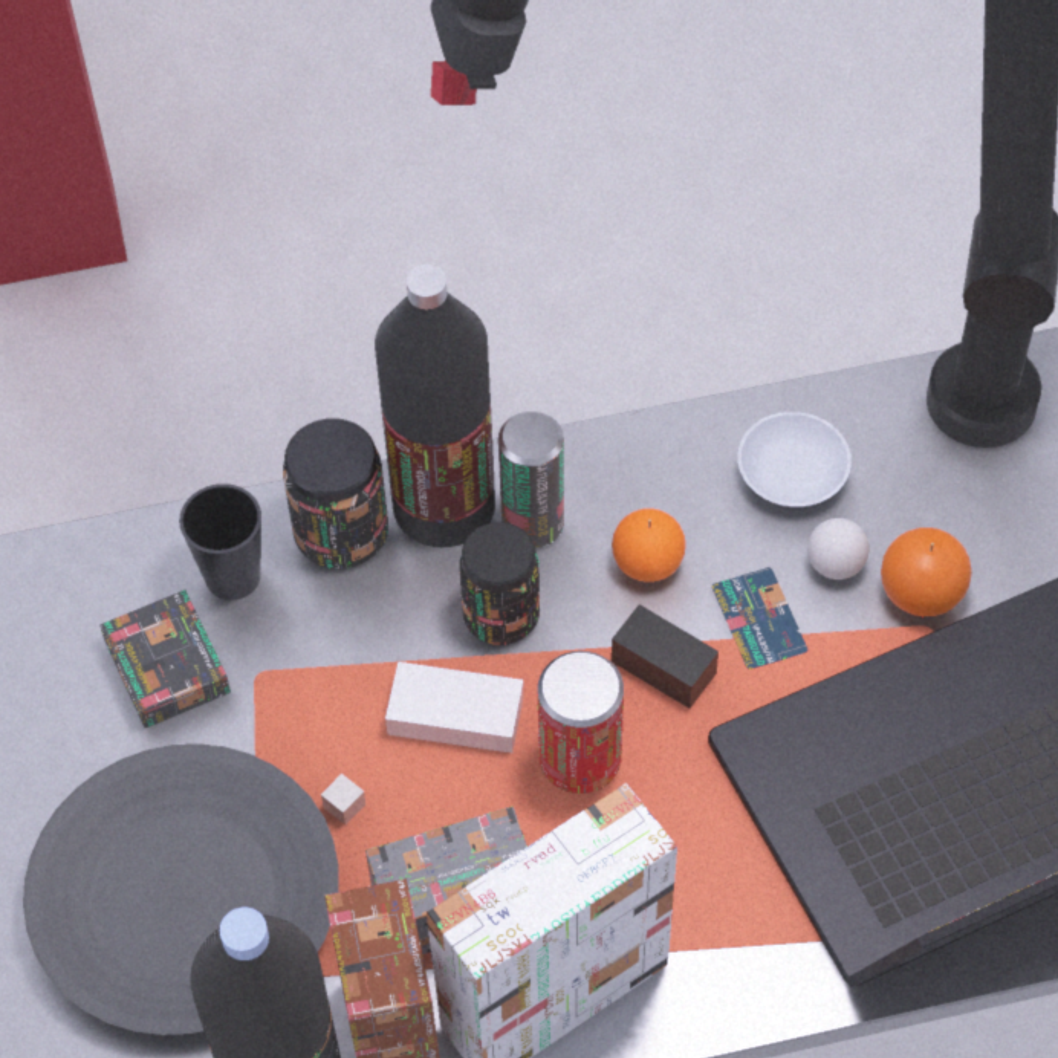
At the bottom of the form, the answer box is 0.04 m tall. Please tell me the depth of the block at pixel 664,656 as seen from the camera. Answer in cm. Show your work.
Physical span: about 5.1 cm
Endpoints: (648, 682), (680, 628)
Span in the image = sqrt((680 - 648)^2 + (682 - 628)^2) = 63 px
Focal length: about 2590 px
Depth = focal length * physical span / span in the image = 2590 * 5.1 / 63 = 209.7 cm
